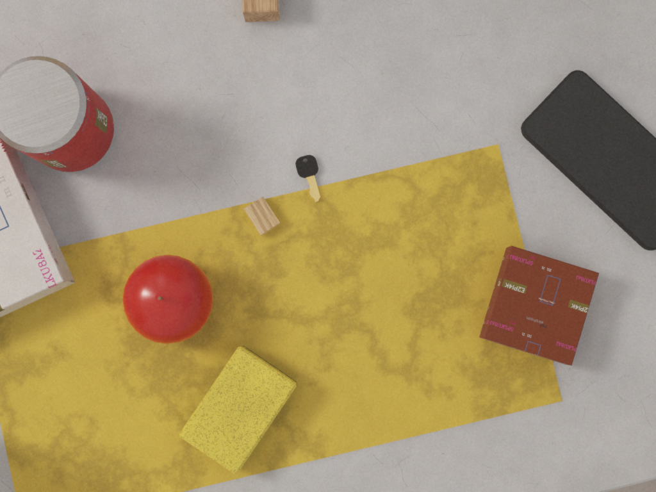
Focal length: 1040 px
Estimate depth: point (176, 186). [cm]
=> 88.7 centimeters
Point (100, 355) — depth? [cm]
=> 87.6 centimeters
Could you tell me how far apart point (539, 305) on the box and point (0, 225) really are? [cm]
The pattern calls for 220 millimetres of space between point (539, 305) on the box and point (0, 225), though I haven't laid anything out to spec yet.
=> 44.1 centimeters
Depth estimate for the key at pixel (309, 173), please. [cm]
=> 88.3 centimeters
